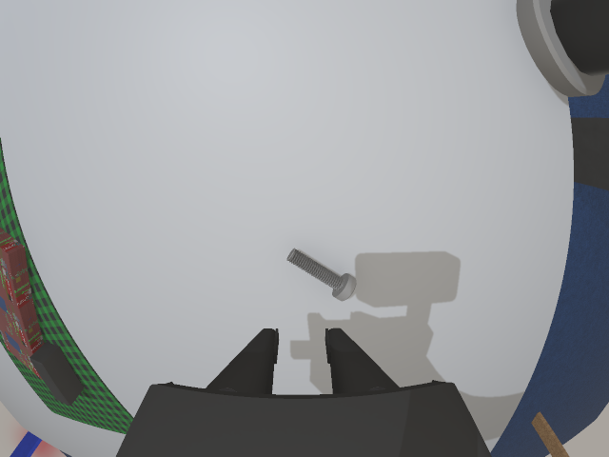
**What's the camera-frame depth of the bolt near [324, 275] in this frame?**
That's 14.3 centimeters.

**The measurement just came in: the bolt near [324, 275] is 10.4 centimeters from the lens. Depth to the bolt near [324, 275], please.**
That's given as 10.4 centimeters.

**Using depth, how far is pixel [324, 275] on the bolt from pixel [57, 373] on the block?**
It comes to 21.7 centimeters.

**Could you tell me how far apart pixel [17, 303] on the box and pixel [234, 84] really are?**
Straight line: 20.2 centimeters.

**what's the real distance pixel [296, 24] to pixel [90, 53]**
I get 10 centimeters.

